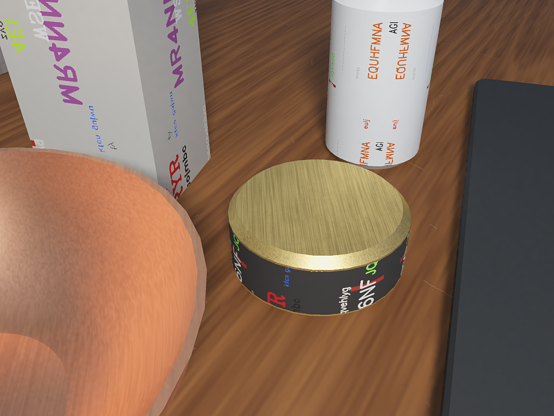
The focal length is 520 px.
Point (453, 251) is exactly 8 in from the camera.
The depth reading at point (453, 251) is 8 in.
